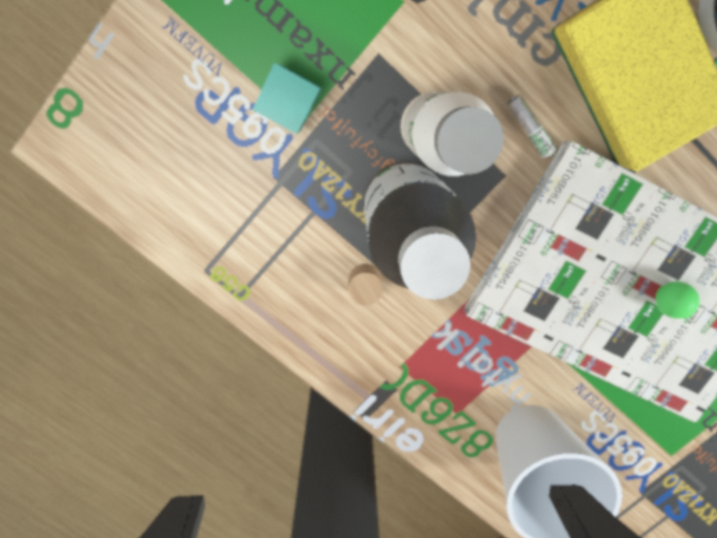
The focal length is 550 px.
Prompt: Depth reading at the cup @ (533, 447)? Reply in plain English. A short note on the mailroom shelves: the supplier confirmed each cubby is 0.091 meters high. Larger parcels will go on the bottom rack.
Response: The cup @ (533, 447) is at a depth of 0.379 meters.

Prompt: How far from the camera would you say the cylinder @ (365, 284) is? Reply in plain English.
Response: In camera coordinates, the cylinder @ (365, 284) has a depth of 0.381 meters.

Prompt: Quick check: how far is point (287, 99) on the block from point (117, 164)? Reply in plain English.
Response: The straight-line distance between point (287, 99) on the block and point (117, 164) is 0.132 meters.

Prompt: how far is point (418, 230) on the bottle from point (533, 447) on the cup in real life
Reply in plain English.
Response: Taking depth into account, point (533, 447) on the cup and point (418, 230) on the bottle are 0.21 meters apart.

